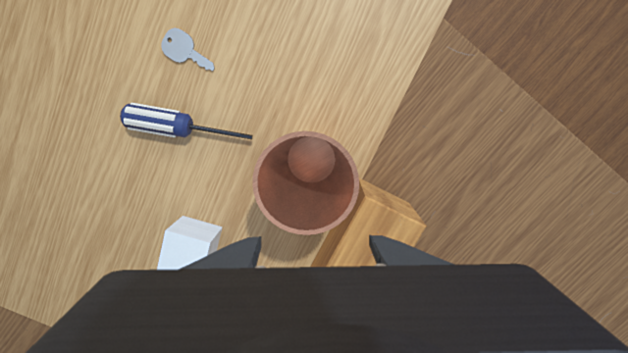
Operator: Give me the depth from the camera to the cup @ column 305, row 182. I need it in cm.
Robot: It's 31.4cm away.
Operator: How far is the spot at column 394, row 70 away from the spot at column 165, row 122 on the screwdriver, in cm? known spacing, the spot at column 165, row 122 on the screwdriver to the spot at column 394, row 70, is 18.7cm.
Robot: I get 18.7cm.
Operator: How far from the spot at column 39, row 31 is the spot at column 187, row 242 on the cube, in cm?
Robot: 20.9cm
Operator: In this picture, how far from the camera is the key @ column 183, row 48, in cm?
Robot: The depth is 29.6cm.
